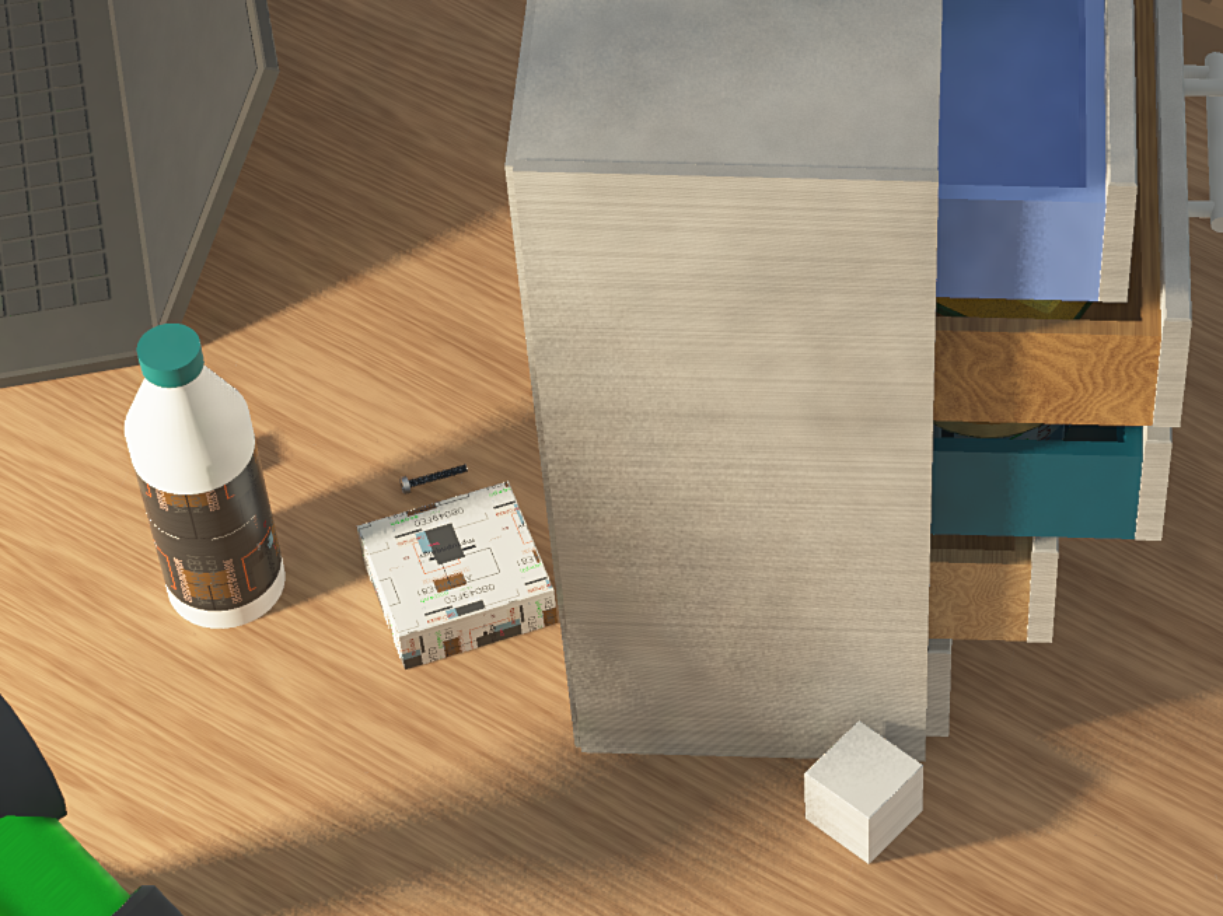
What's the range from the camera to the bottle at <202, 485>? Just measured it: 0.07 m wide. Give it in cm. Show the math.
Physical size = 7.0 cm (given)
Edges: (140, 490), (260, 460)
Size in pixels = sqrt((260 - 140)**2 + (490 - 460)**2) = 124 px
Focal length ~ 3440 px
Distance = focal length * physical size / size in pixels = 3440 * 7.0 / 124 = 194.2 cm
